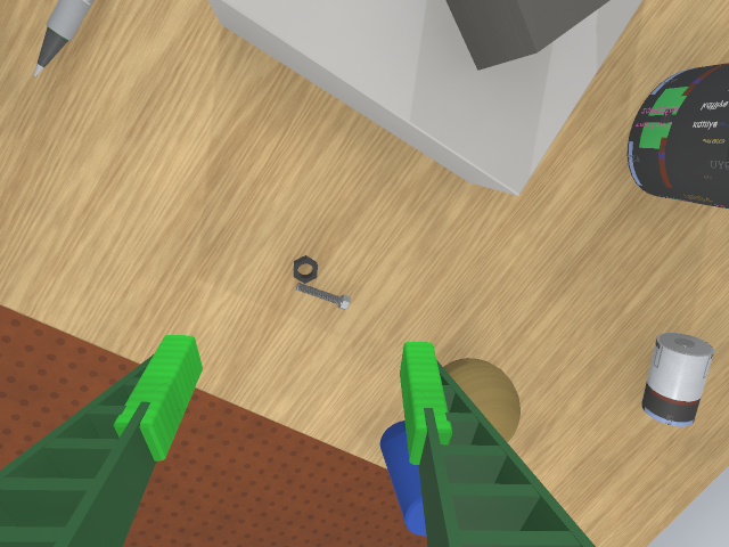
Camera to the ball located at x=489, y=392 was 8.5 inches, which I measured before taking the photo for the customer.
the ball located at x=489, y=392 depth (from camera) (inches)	8.5
